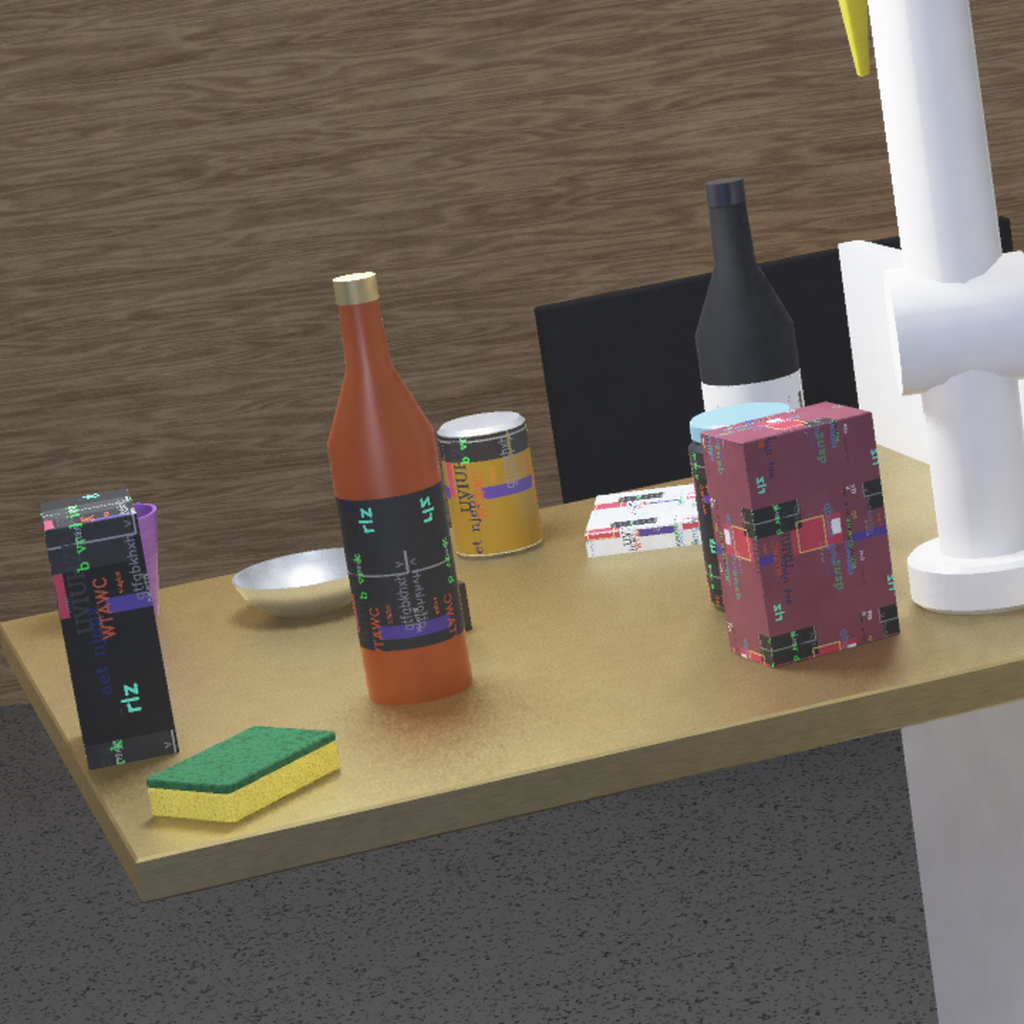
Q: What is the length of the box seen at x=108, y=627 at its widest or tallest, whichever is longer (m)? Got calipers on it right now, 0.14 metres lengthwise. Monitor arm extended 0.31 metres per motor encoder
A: 0.14
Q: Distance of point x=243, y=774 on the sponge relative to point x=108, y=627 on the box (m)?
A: 0.15
